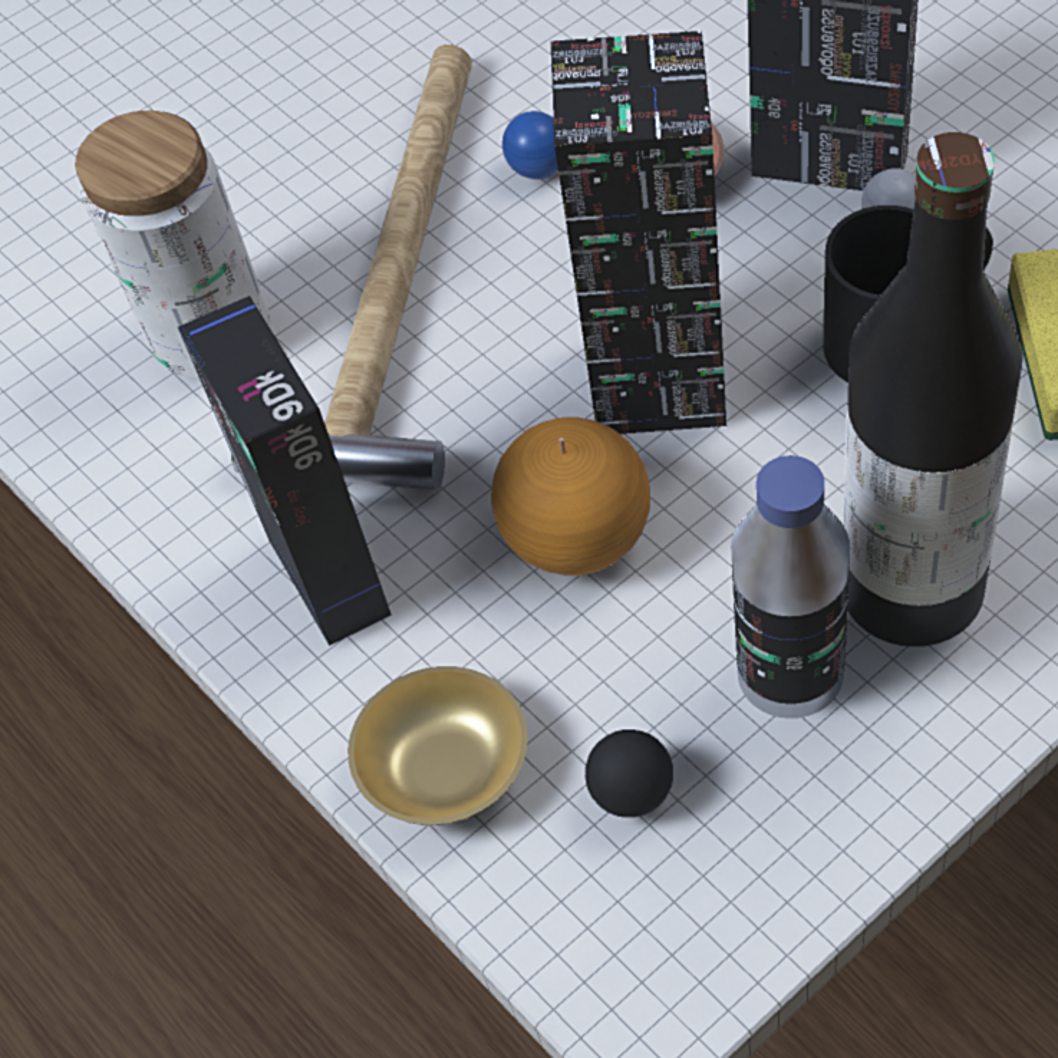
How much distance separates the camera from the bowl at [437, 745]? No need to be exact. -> 92 cm.
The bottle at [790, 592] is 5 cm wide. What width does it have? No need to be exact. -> 5 cm.
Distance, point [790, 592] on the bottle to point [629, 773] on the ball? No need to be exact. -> 11 cm.
